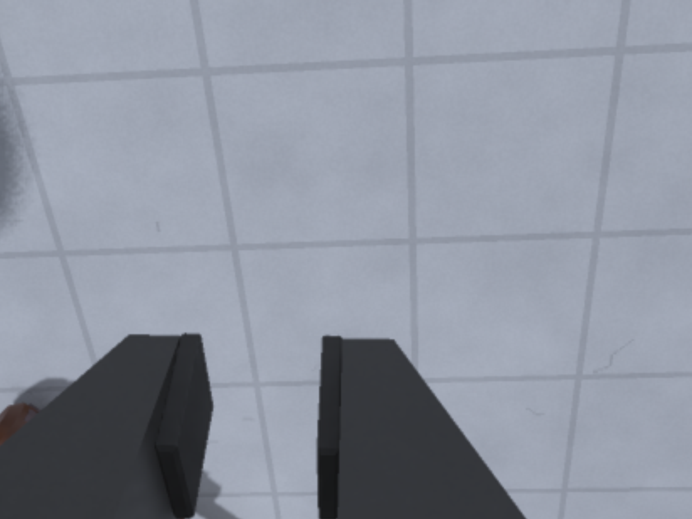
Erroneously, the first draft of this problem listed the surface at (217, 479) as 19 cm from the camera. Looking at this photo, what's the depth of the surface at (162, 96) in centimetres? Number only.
18.8
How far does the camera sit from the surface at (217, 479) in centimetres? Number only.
25.8
